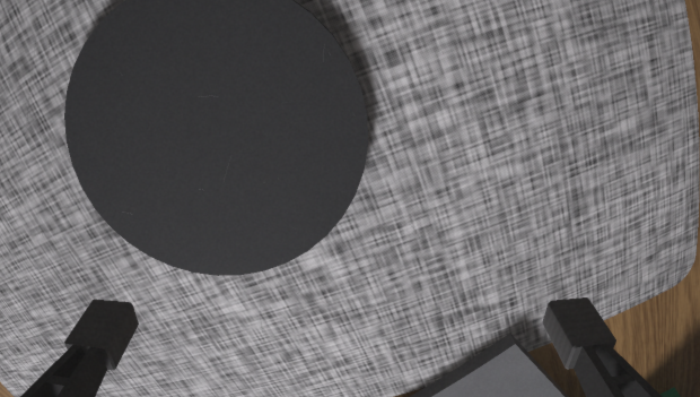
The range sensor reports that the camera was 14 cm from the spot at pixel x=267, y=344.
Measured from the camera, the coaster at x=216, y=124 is 10.5 cm away.
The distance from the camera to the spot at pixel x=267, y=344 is 14 cm.
